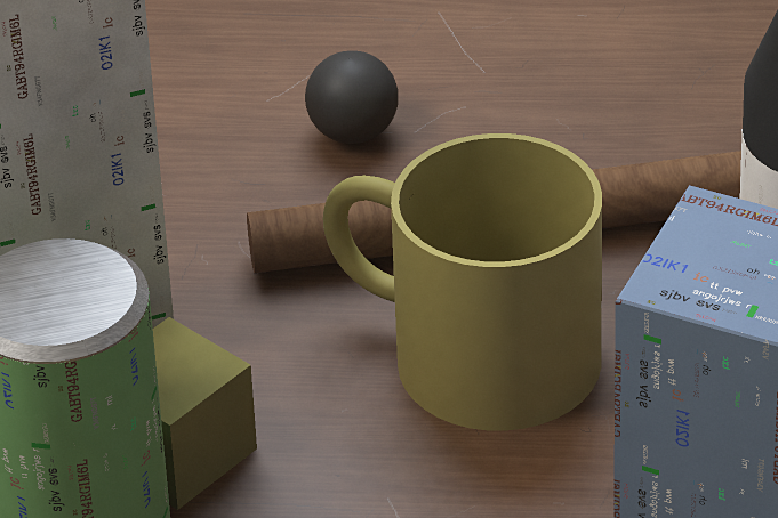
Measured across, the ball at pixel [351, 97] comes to 0.04m.
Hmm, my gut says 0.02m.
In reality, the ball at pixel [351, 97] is 0.04m wide.
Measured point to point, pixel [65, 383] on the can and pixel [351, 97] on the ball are 0.28m apart.
